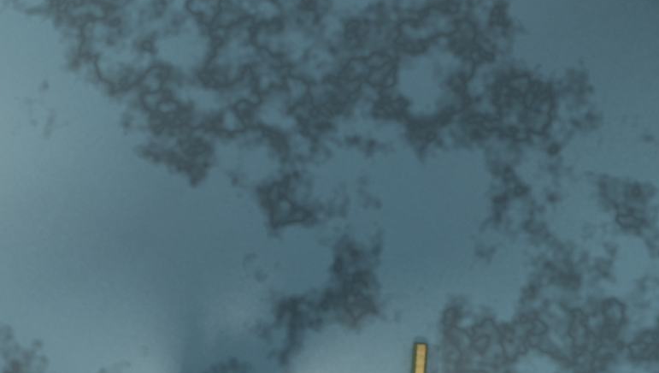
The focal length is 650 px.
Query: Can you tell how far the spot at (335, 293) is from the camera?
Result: 138 mm.
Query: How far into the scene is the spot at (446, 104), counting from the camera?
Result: 139 mm.
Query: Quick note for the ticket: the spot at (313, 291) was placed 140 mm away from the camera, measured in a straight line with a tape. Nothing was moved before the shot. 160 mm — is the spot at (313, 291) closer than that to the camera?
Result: Yes.
